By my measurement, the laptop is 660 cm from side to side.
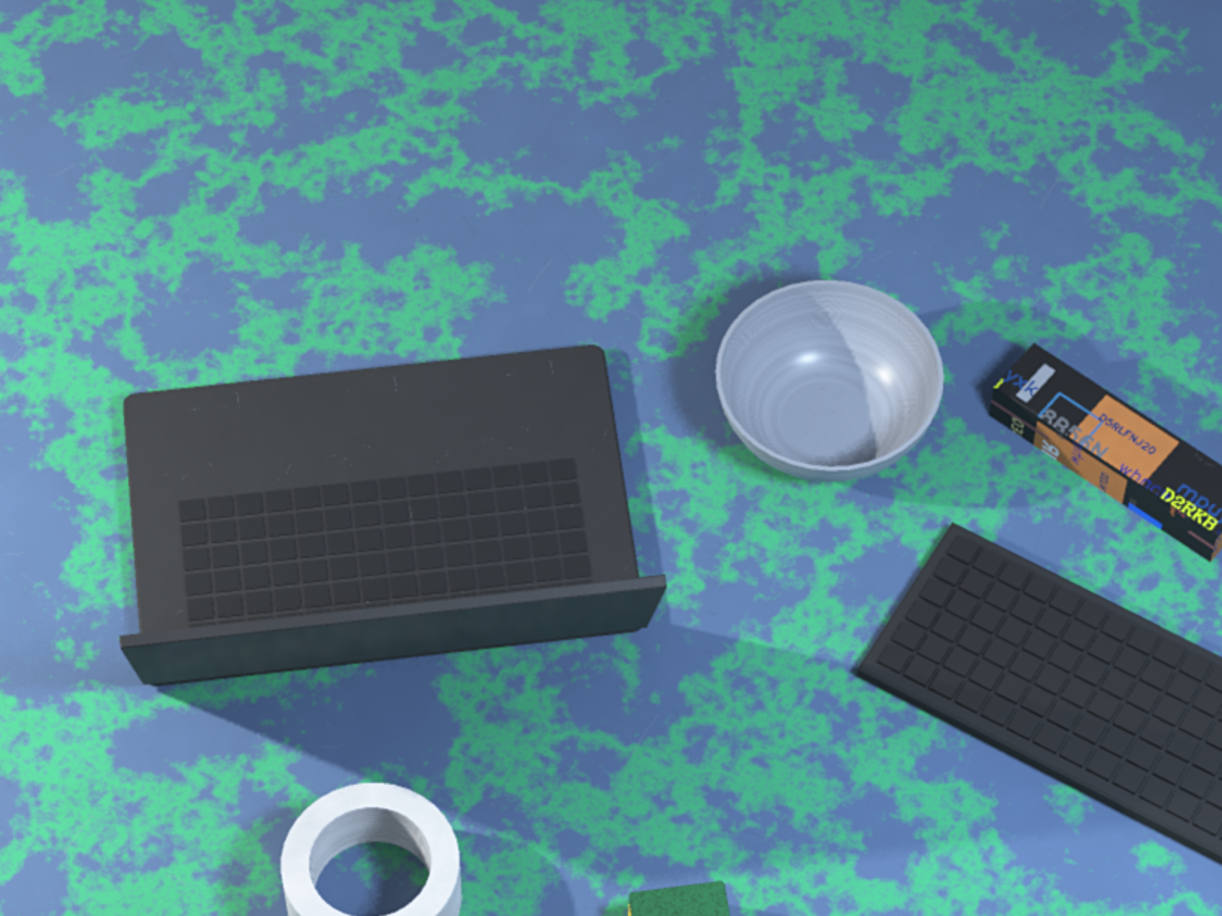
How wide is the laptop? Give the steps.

660 cm can't be right, so I'll go by the picture.
Depth ≈ 255.3 cm
Edge pixels: (133, 541), (624, 485)
Size in the image = √((624 − 133)² + (541 − 485)²) = 494 px
Focal length ≈ 3850 px
Actual size = depth × size in the image / focal length = 255.3 × 494 / 3850 = 32.8 cm
